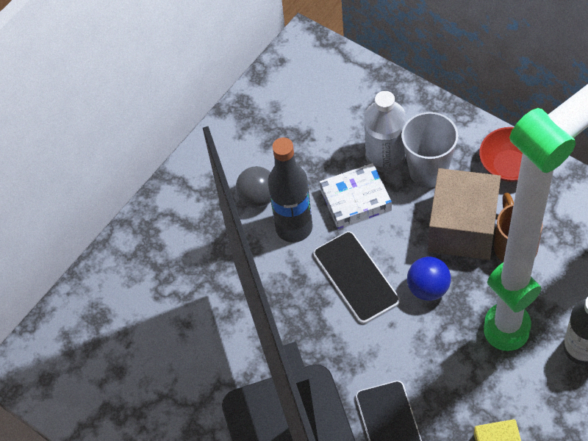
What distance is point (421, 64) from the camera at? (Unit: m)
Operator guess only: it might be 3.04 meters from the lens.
2.43 meters.
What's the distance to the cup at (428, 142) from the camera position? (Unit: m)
2.07 meters.
